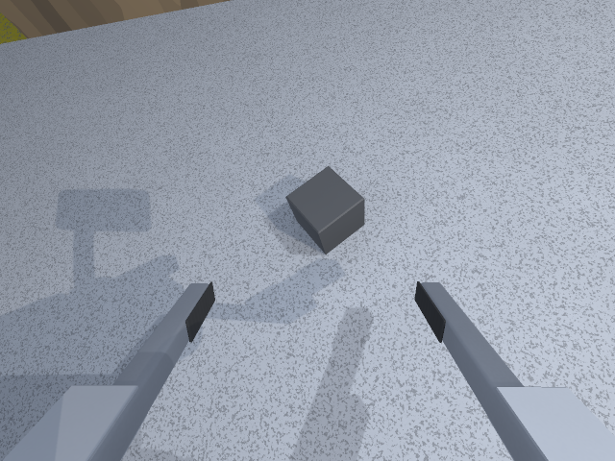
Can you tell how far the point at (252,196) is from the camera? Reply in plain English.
Approximately 25.9 cm.
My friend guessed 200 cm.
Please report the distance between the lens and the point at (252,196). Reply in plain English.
It's 25.9 cm away.
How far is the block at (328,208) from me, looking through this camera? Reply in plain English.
That's 19.1 cm.
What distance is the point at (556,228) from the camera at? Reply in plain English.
The point at (556,228) sits about 19.6 cm away.
